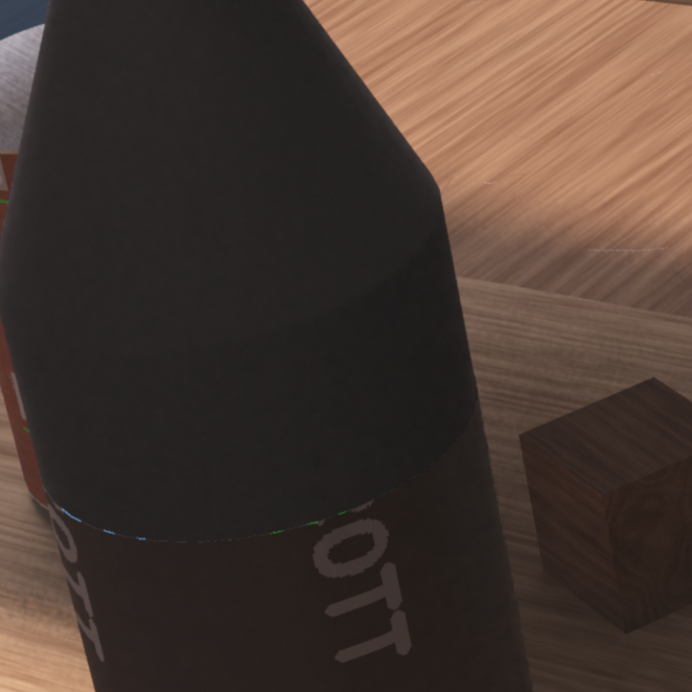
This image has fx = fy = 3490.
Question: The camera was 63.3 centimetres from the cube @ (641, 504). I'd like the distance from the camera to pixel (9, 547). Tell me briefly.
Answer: Depth: 71.1 centimetres.

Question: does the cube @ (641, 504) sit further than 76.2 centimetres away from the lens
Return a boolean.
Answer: false

